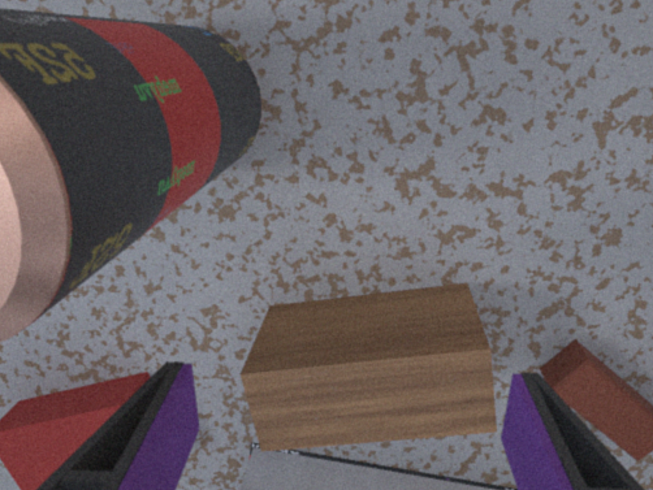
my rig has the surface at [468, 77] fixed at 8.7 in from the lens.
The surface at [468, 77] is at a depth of 8.7 in.
